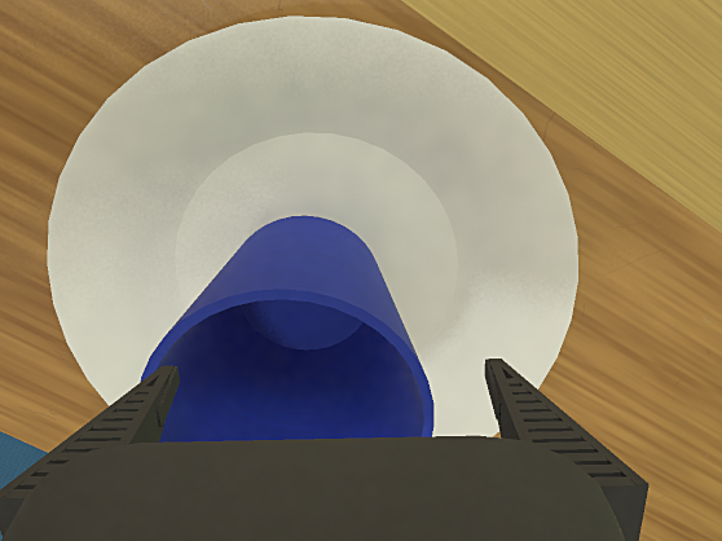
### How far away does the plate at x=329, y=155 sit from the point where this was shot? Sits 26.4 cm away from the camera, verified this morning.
26.4 cm

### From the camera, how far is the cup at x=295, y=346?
29.2 cm

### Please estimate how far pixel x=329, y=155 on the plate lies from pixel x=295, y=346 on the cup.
7.7 cm

